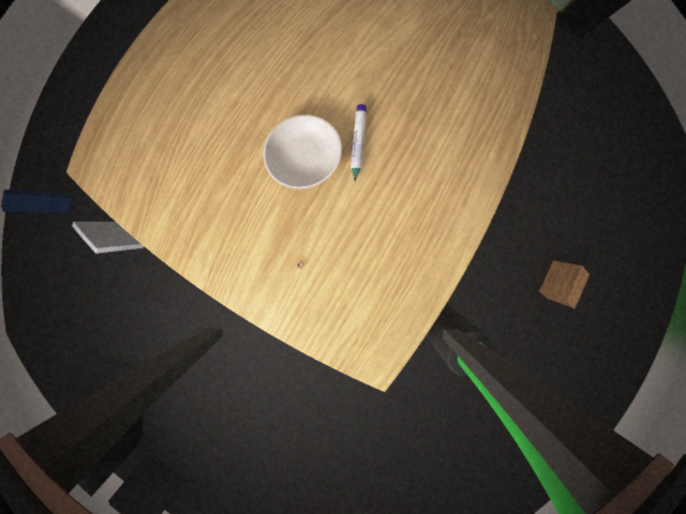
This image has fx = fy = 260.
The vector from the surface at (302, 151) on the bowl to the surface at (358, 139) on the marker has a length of 8.9 cm.
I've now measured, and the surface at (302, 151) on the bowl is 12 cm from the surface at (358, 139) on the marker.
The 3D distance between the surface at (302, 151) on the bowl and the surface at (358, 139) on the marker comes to 12 cm.
